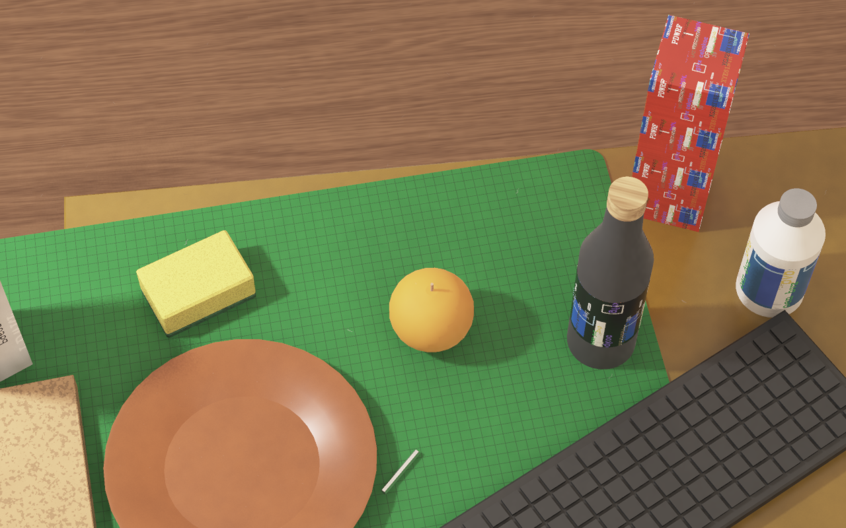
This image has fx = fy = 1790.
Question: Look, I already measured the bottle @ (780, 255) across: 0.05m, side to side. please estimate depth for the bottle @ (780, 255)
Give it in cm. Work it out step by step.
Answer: Actual size ~ 5.0 cm (your figure)
Endpoints: (748, 241), (816, 263)
Size in pixels = sqrt((816 - 748)**2 + (263 - 241)**2) = 71 px
Depth = focal length * actual size / size in pixels = 1790 * 5.0 / 71 = 126.1 cm
